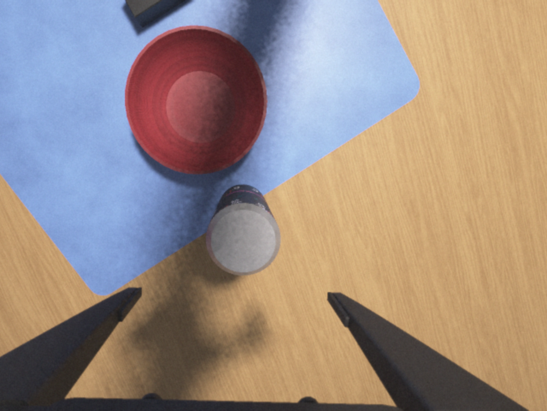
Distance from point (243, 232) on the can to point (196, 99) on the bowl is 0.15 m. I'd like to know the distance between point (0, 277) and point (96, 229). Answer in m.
About 0.11 m.

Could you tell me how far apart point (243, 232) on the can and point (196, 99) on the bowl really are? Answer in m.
0.15 m.

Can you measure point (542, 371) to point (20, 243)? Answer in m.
About 0.55 m.

